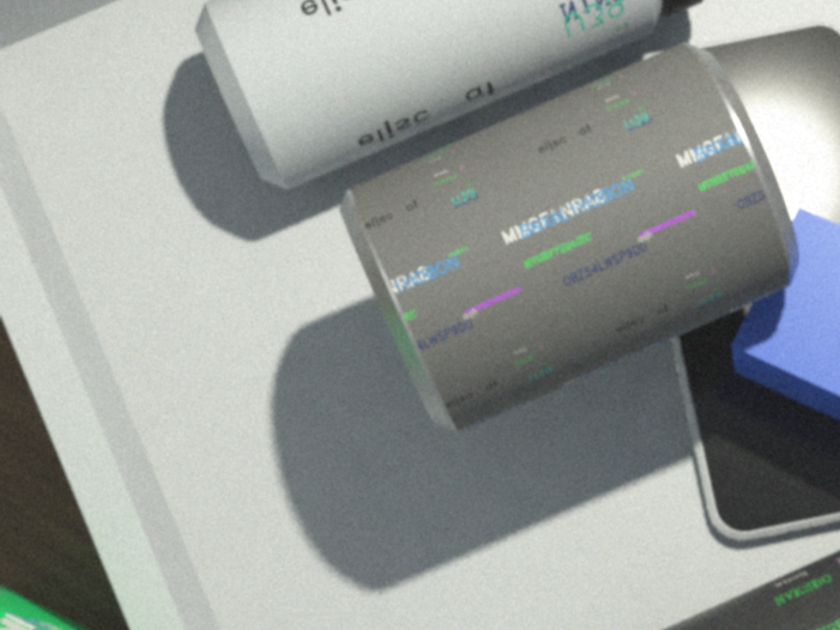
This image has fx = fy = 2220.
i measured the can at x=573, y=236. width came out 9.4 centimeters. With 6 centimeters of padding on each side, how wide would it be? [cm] 21.4
